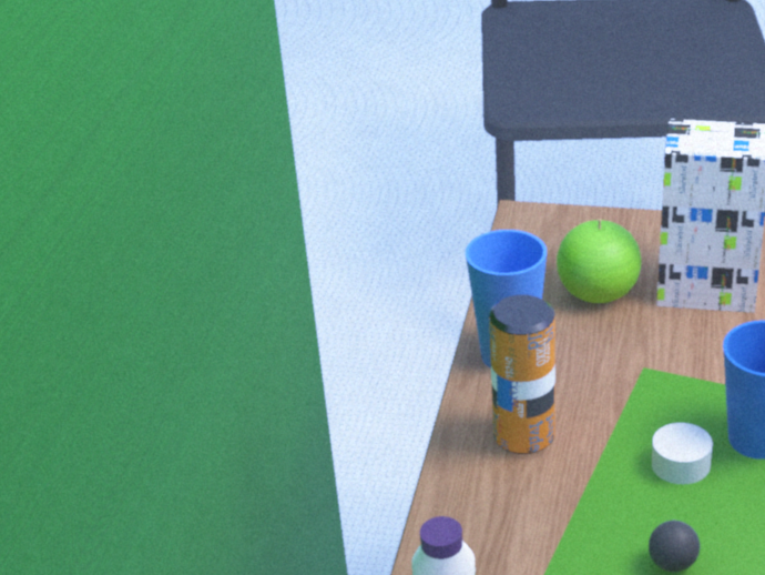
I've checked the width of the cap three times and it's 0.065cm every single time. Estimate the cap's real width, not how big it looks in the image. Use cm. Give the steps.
0.065cm can't be right, so I'll go by the picture.
Distance from the camera ~ 121.0 cm
Opposite edges: (652, 453), (711, 453)
Apparent span = 711 - 652 = 59 px
Focal length ~ 1470 px
Actual span = distance from the camera * apparent span / focal length = 121.0 * 59 / 1470 = 4.9 cm
